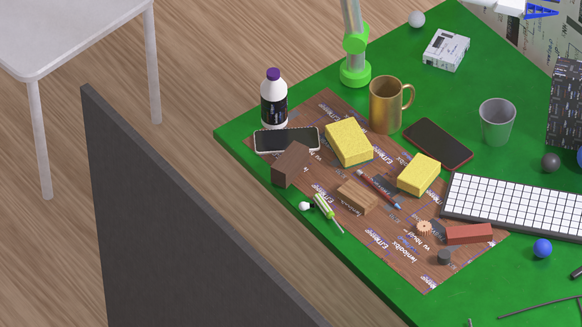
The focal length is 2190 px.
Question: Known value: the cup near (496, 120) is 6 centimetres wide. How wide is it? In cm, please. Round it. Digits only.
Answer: 6

